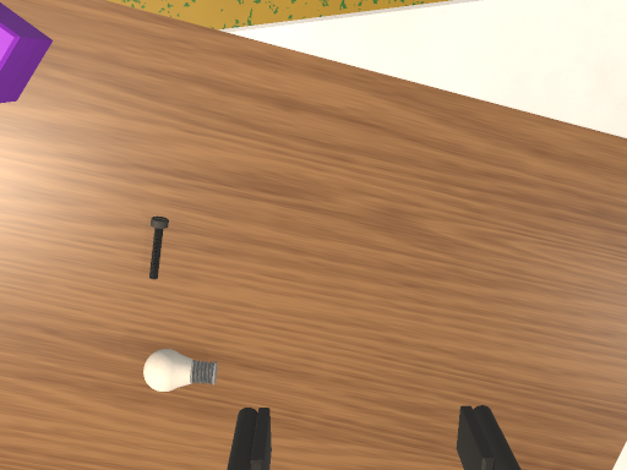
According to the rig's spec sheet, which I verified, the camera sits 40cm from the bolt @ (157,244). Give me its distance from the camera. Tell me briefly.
Using the given value, 40cm.
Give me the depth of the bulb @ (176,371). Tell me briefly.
Depth: 41.2cm.
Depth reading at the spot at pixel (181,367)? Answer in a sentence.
The camera is 41.5cm from the spot at pixel (181,367).
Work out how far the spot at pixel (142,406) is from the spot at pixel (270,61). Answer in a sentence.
I get 30cm.
